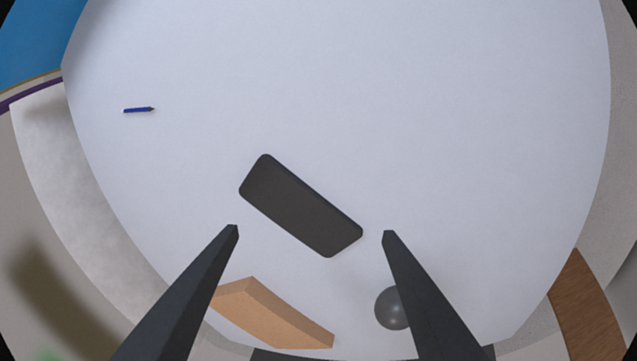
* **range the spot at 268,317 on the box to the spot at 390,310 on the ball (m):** 0.229
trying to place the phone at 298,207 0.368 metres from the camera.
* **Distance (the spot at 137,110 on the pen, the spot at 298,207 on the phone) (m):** 0.261
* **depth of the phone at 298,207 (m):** 0.232
